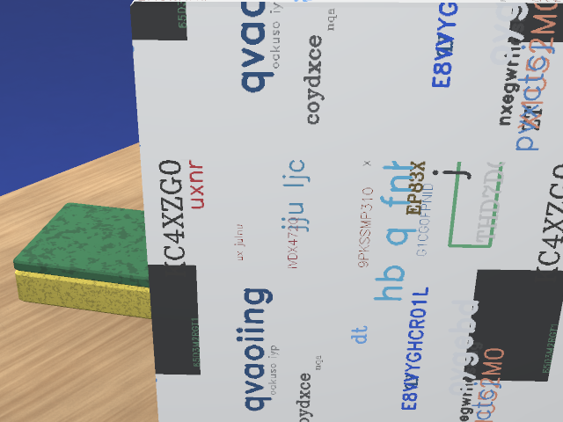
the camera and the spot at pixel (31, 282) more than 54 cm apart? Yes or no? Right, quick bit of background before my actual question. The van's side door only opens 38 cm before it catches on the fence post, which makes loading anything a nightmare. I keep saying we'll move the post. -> No.
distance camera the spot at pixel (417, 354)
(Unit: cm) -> 21 cm.
